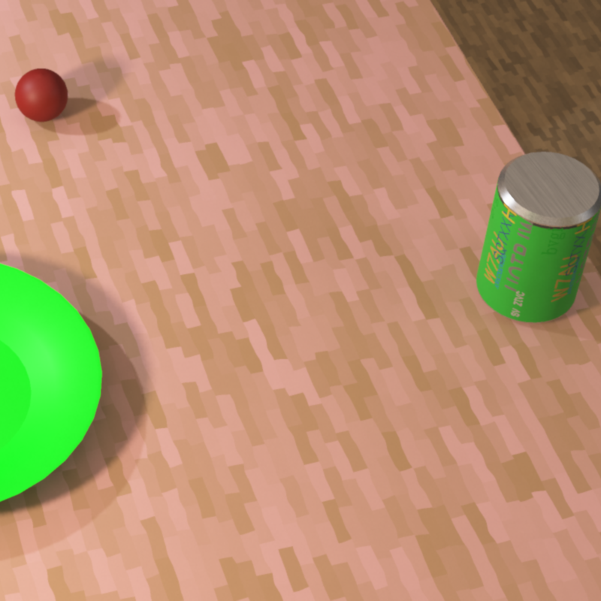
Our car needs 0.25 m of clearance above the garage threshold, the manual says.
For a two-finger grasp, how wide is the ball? About 0.04 m
